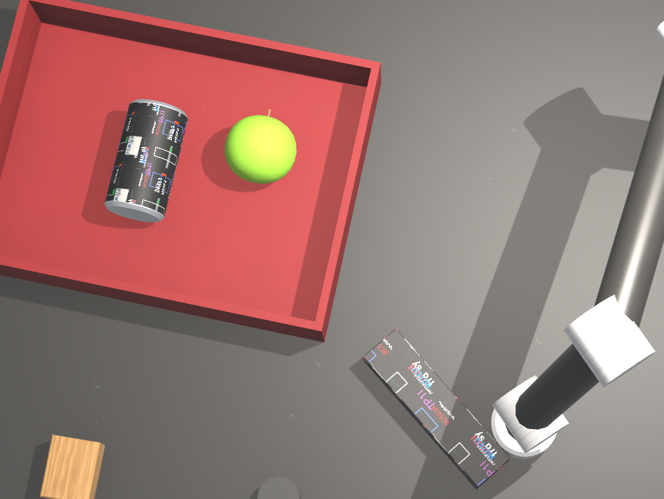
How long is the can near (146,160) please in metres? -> About 0.13 m, I think.
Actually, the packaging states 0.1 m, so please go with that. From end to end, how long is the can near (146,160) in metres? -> 0.1 m end to end.
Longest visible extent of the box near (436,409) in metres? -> 0.14 m end to end.
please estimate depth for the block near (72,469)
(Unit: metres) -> 1.39 m from the camera.
